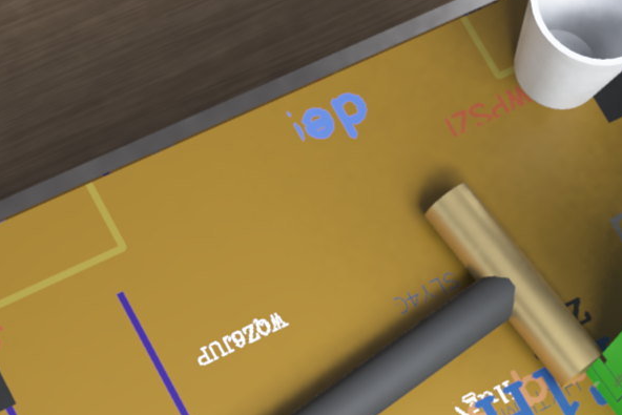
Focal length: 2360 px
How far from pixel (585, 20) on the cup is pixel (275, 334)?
23.7 cm.

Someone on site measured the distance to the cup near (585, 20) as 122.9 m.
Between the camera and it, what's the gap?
122.9 m can't be right. It looks like about 122.9 cm.

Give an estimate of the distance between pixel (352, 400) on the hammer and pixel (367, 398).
0.8 cm.

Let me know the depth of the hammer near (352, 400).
112.8 cm.

